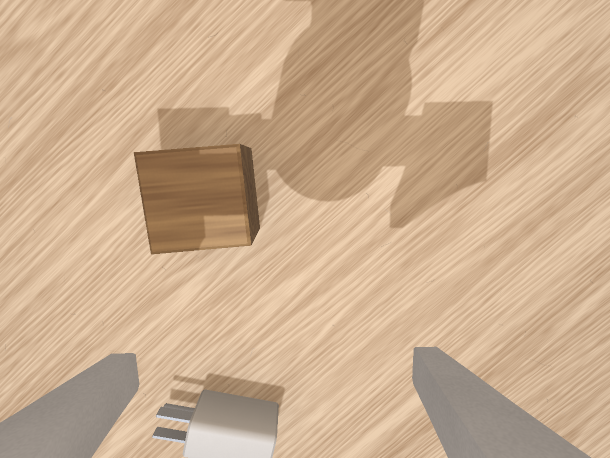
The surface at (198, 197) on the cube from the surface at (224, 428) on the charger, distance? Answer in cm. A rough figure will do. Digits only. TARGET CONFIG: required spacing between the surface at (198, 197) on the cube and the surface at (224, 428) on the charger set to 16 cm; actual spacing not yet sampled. 12
